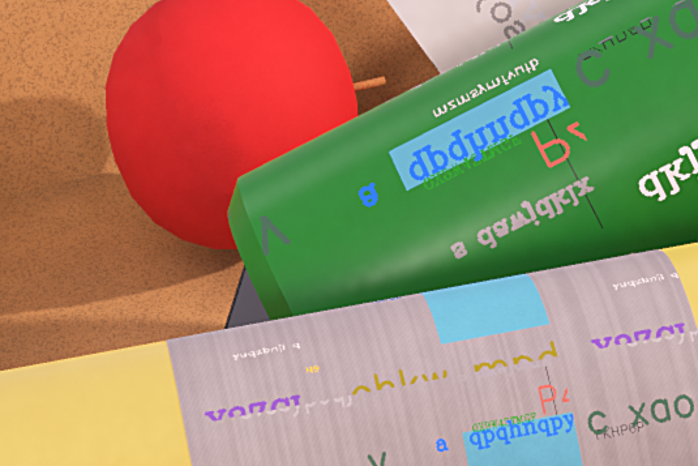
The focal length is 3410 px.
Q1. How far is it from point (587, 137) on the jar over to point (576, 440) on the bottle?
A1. Around 3.8 in.

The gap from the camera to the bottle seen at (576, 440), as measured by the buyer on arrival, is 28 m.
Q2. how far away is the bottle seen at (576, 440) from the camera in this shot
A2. Roughly 28 in. The 28 m figure must have the wrong number or unit.

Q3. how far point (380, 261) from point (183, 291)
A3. Around 10.8 in.

